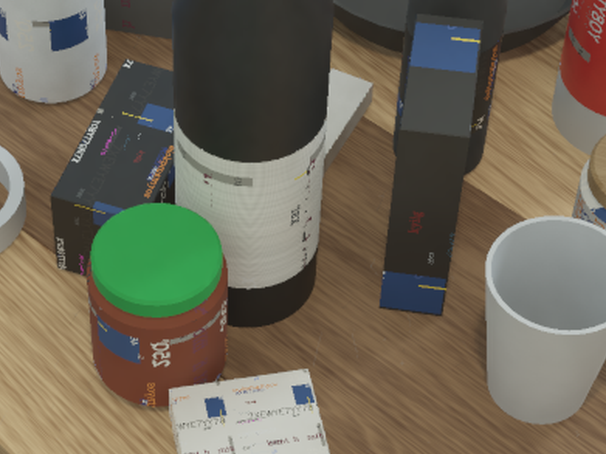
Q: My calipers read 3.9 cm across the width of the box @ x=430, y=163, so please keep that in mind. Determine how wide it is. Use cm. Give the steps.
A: True span = 3.9 cm (your figure)
No estimate is needed, so the answer is 3.9 cm.
